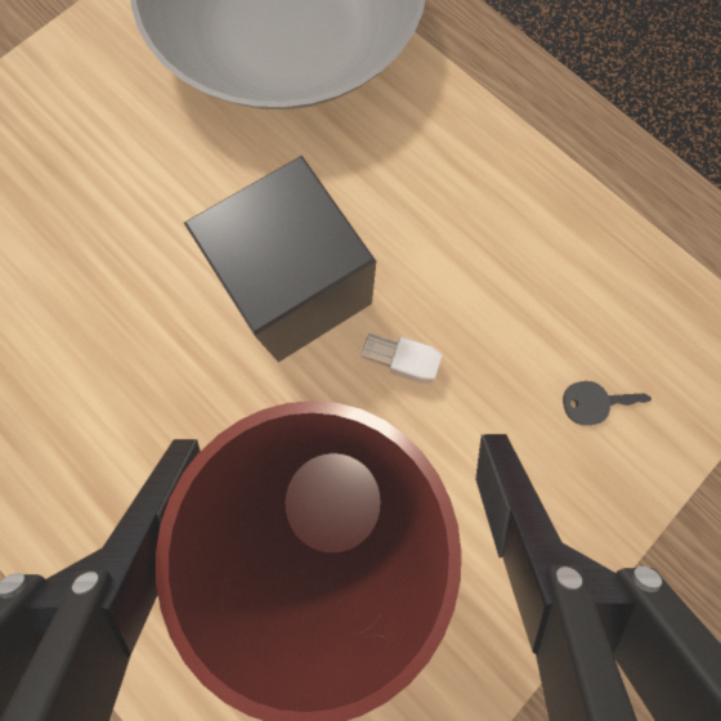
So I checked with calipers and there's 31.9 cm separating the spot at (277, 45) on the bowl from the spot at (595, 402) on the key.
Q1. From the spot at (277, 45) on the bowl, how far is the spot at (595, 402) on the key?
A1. 31.9 cm

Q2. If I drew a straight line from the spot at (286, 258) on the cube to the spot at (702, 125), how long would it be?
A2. 192.9 cm

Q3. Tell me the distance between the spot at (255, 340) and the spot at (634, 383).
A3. 23.4 cm

